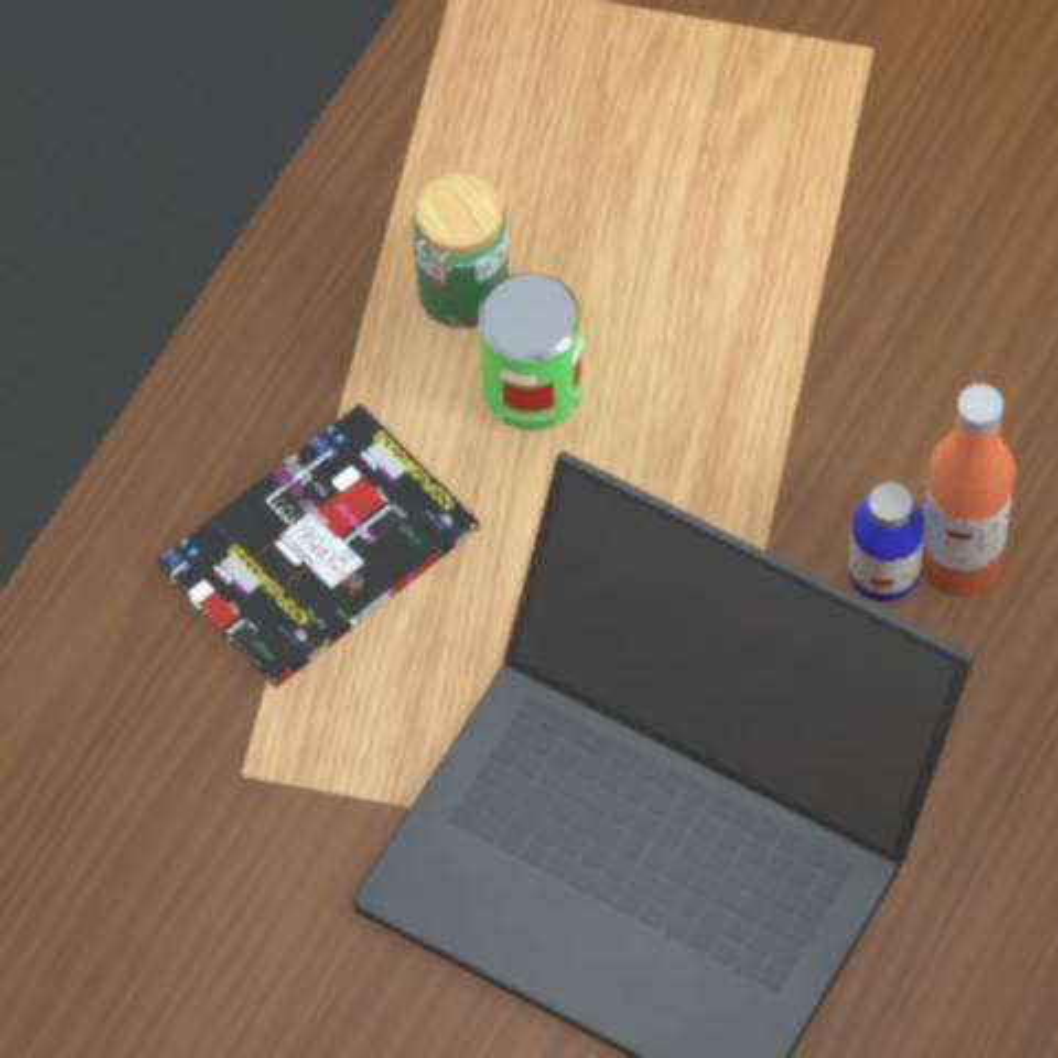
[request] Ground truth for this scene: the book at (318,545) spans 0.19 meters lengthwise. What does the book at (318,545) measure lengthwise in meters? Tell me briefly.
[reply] 0.19m.
